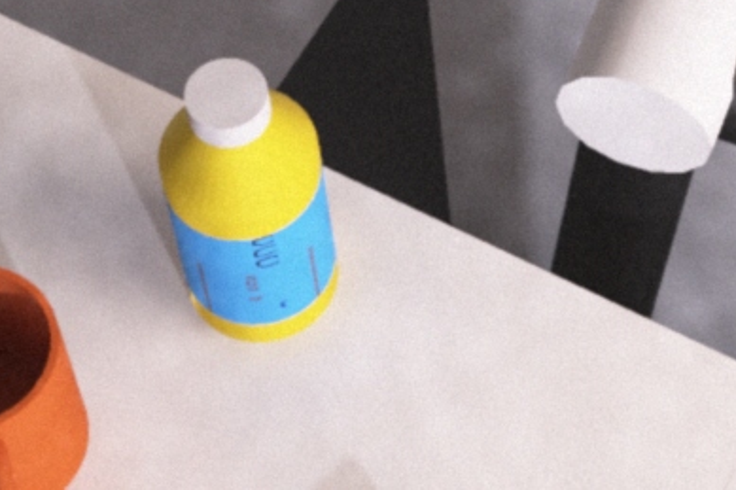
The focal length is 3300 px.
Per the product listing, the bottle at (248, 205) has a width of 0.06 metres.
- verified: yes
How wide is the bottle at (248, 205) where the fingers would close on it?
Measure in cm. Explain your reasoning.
Real size = 6.0 cm (from the question)
There's nothing to calculate: the width is 6.0 cm.
